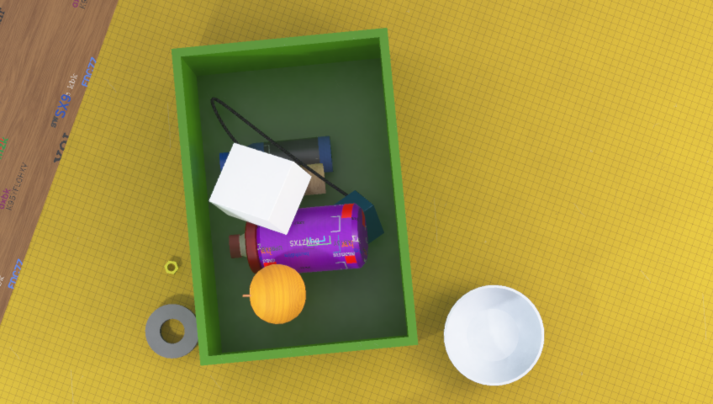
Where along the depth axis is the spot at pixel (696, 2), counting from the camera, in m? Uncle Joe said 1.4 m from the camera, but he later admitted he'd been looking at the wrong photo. 2.86 m.
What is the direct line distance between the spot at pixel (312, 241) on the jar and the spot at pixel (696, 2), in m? 0.61 m.
